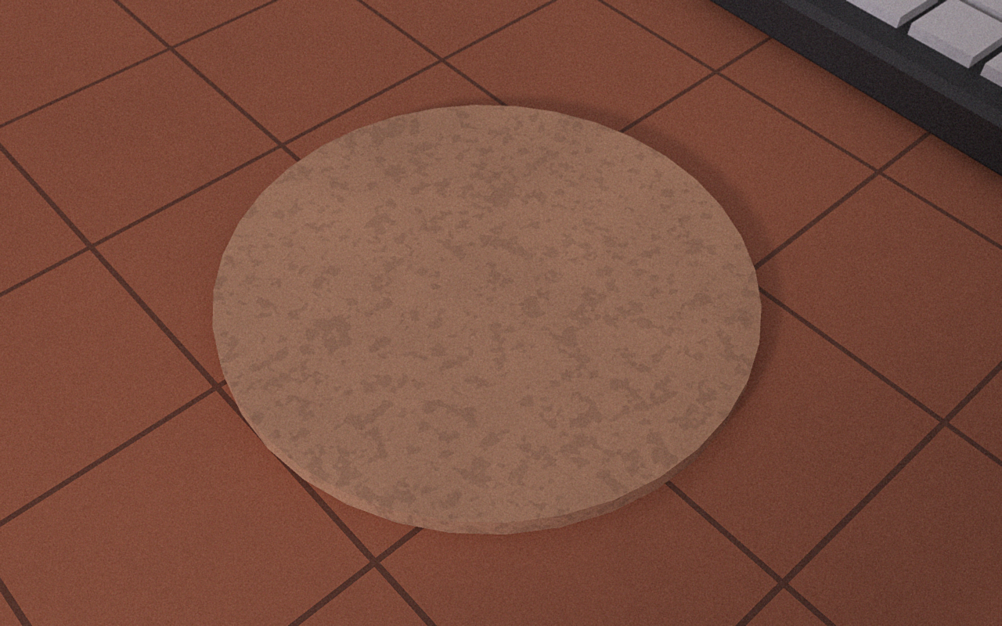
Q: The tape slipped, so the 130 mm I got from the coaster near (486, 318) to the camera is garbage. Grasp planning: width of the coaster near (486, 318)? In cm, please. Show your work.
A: Depth: about 19.9 cm
Endpoints: (213, 311), (759, 327)
Span in pixels = sqrt((759 - 213)^2 + (327 - 311)^2) = 546 px
Focal length: about 1060 px
Actual span = depth * span in pixels / focal length = 19.9 * 546 / 1060 = 10.3 cm
